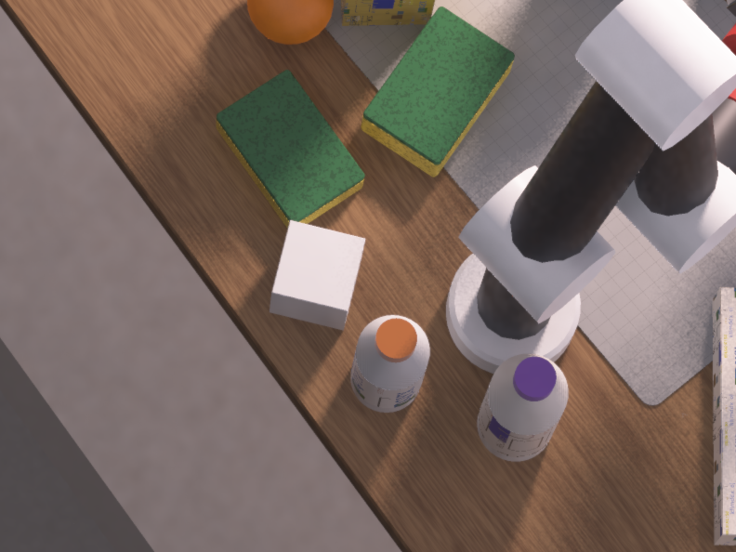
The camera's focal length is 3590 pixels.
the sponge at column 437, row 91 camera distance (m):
2.72
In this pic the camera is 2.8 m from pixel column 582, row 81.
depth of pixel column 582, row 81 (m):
2.8
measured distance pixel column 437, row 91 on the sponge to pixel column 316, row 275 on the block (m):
0.18
